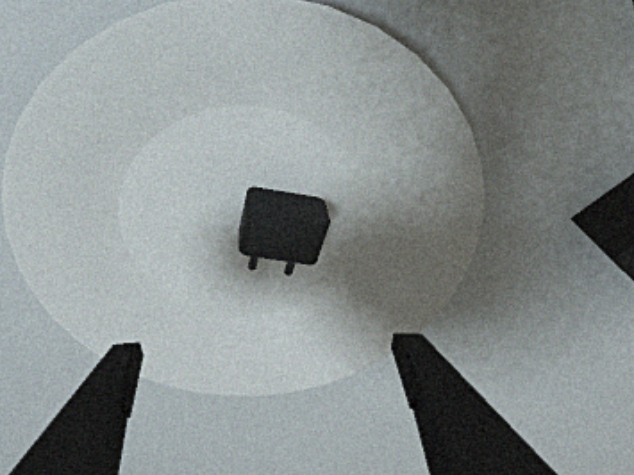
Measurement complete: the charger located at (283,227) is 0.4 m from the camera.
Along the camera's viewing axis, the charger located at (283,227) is 0.4 m out.
